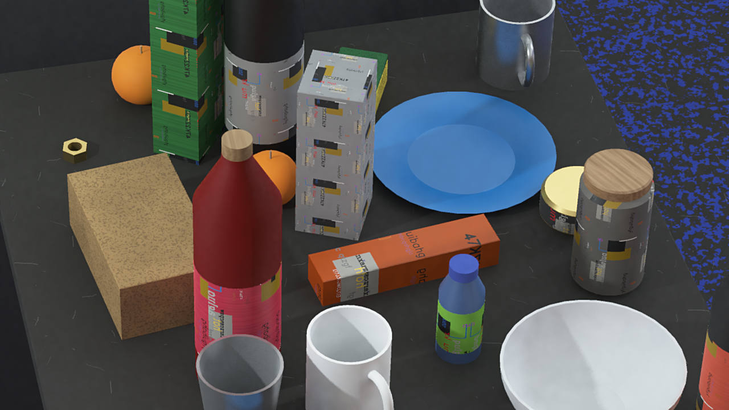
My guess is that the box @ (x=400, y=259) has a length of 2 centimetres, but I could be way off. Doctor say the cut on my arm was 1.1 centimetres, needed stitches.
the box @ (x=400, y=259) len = 21 centimetres
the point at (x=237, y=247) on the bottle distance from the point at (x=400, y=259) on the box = 30 centimetres
